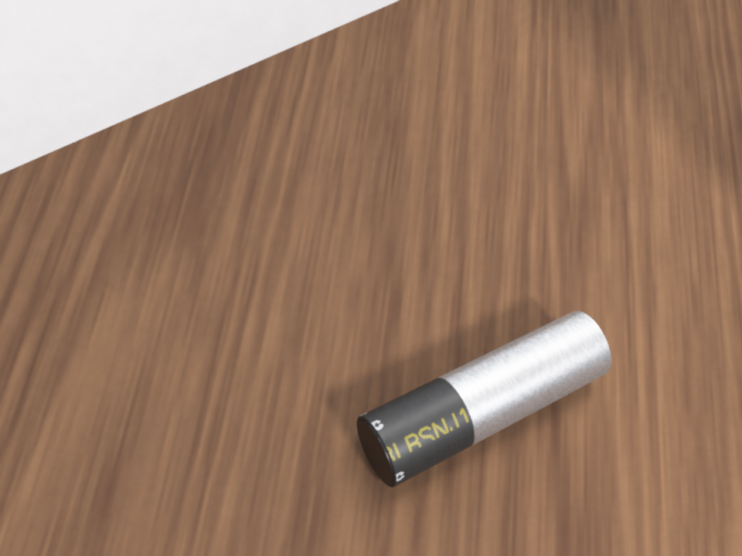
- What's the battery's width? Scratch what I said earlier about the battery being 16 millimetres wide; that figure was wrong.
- ~14 millimetres
